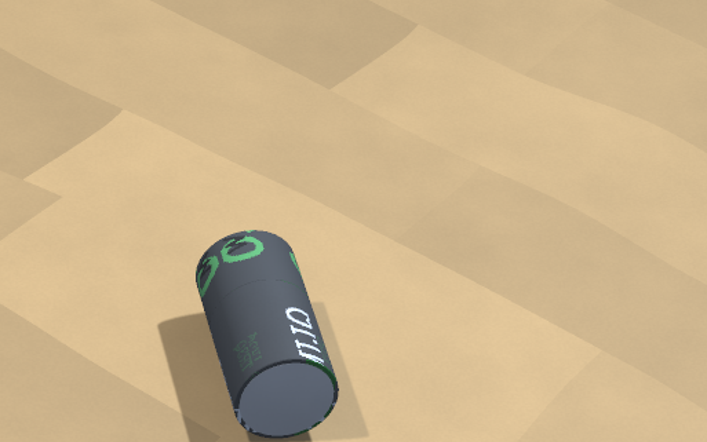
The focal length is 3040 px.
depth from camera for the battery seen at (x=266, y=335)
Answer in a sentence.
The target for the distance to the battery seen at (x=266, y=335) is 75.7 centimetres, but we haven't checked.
In camera coordinates, the battery seen at (x=266, y=335) has a depth of 73.5 centimetres.
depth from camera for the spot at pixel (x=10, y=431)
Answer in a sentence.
The spot at pixel (x=10, y=431) is at a depth of 73.4 centimetres.
